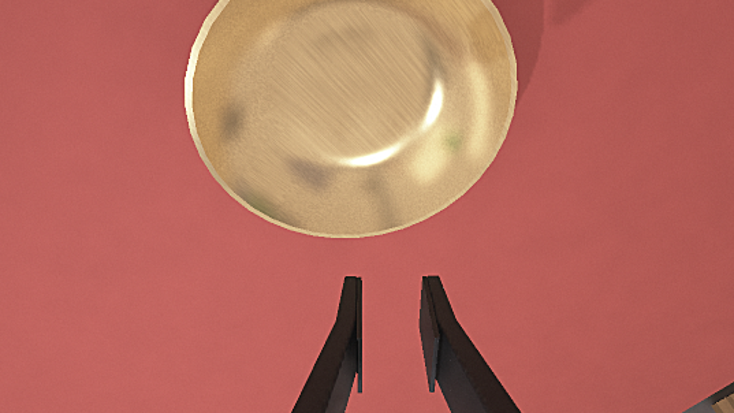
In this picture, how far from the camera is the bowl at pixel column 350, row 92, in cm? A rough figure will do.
24 centimeters

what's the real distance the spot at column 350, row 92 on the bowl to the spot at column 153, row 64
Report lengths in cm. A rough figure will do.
10 centimeters

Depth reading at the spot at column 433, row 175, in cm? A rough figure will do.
27 centimeters

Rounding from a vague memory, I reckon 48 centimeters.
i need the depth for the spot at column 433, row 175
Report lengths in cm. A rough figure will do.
27 centimeters

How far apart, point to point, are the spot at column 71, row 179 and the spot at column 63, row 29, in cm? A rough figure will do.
9 centimeters

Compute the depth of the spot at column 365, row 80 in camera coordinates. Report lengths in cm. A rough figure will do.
24 centimeters

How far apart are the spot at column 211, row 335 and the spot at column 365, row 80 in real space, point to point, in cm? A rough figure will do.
27 centimeters

